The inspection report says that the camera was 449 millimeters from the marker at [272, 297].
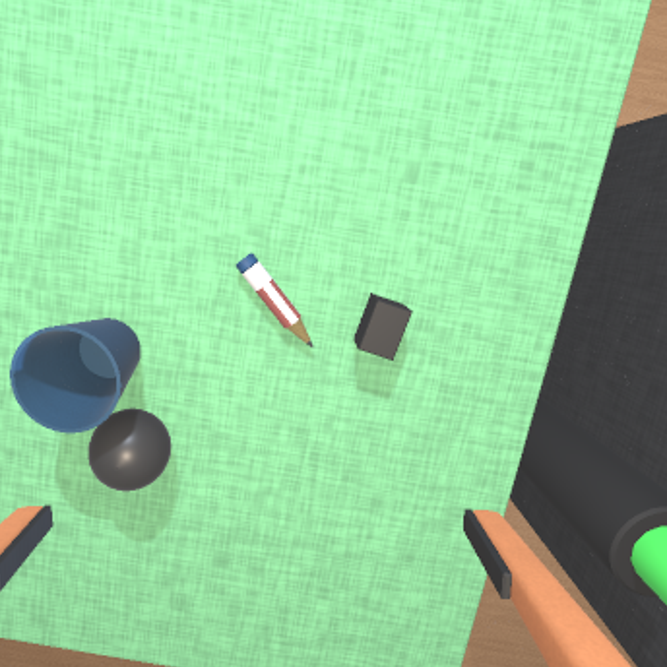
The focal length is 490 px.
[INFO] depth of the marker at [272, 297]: 449 millimeters
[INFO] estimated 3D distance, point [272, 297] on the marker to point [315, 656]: 411 millimeters
